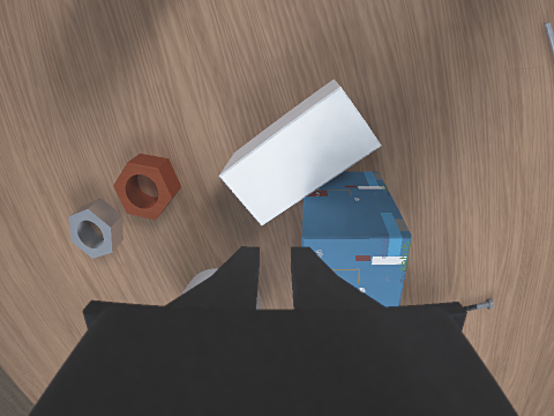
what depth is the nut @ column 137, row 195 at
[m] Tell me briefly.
Looks like 0.245 m.

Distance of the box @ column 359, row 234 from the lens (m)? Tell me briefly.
Roughly 0.158 m from the viewpoint.

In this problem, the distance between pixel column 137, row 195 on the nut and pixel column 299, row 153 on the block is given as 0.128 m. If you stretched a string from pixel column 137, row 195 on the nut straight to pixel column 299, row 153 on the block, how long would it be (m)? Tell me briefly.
The answer is 0.128 m.

